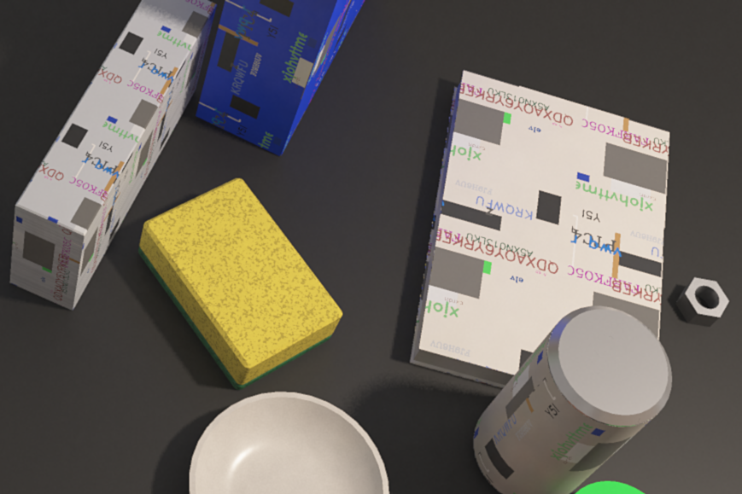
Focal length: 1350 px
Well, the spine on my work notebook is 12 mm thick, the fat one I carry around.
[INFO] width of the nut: 30 mm
